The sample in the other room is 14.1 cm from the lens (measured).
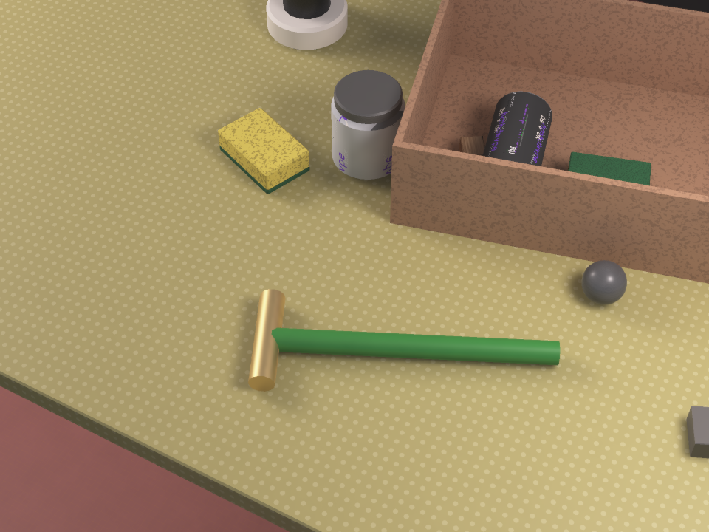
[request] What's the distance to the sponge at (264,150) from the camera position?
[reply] 143.8 cm.
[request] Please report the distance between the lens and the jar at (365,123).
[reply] 138.2 cm.
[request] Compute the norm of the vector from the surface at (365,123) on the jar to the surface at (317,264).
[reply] 16.2 cm.
